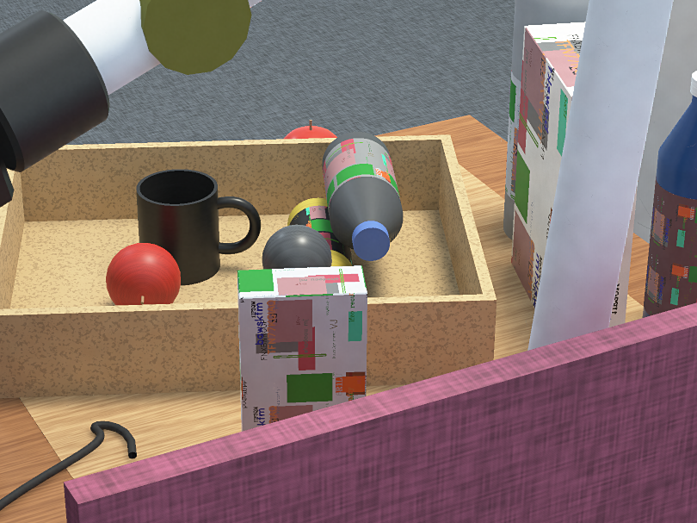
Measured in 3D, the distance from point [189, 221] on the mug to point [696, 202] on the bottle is 421 mm.
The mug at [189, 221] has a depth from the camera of 1577 mm.
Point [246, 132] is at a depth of 3726 mm.
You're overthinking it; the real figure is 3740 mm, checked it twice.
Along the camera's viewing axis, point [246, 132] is 3740 mm out.
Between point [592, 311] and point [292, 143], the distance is 601 mm.
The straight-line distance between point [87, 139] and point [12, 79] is 2770 mm.
